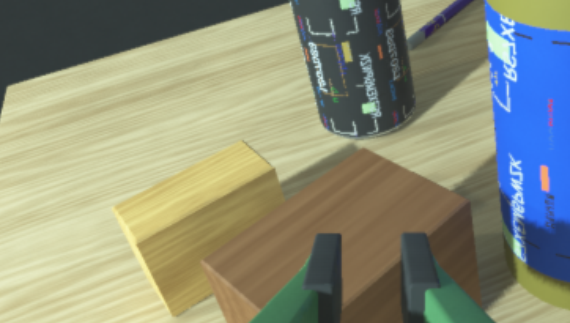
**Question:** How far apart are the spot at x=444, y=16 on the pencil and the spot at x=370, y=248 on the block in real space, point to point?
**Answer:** Around 0.263 m

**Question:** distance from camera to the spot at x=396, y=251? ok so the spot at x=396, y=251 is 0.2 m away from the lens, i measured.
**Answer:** 0.2 m

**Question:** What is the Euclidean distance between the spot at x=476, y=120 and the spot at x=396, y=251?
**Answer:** Around 0.159 m

